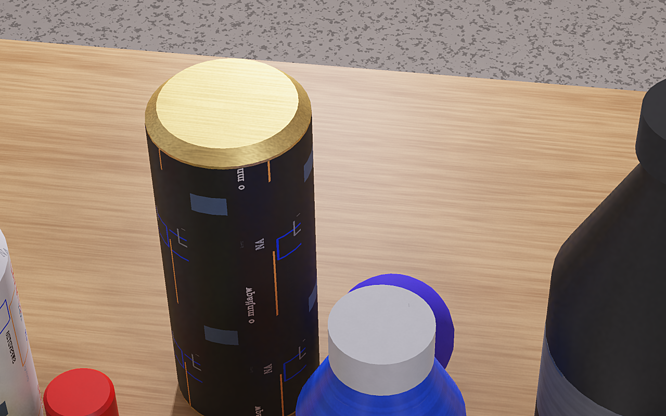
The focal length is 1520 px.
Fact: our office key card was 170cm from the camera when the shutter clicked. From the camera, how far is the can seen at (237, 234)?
48.5cm
